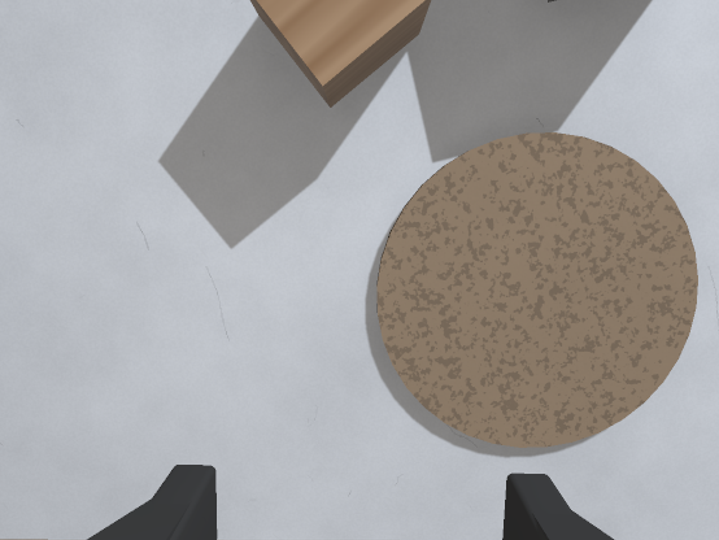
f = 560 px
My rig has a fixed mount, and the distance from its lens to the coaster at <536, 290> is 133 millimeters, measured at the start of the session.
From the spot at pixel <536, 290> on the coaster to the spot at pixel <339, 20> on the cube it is 75 millimeters.
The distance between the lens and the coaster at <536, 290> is 133 millimeters.
